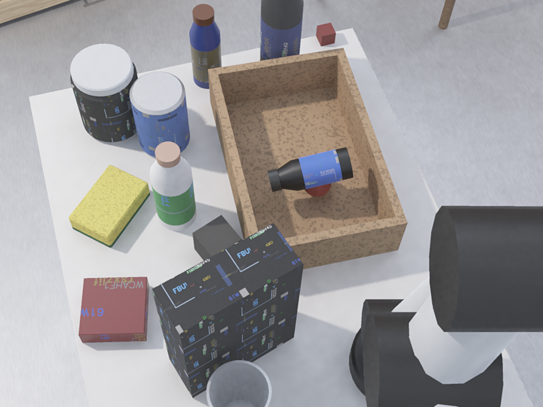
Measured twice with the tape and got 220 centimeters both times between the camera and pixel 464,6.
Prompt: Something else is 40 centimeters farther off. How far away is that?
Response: 260 centimeters

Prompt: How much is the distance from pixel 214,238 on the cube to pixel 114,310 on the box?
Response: 14.1 centimeters

